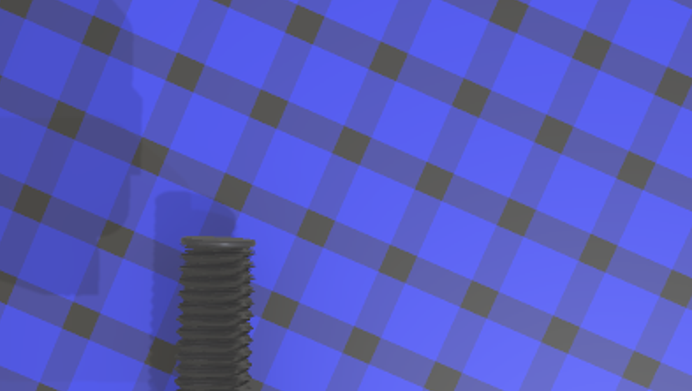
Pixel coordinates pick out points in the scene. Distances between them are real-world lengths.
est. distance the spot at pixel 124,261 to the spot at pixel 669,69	154 mm.
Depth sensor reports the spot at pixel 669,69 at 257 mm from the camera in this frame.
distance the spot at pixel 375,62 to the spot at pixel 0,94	100 mm.
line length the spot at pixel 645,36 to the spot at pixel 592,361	88 mm.
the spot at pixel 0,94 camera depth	248 mm.
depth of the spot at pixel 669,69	257 mm.
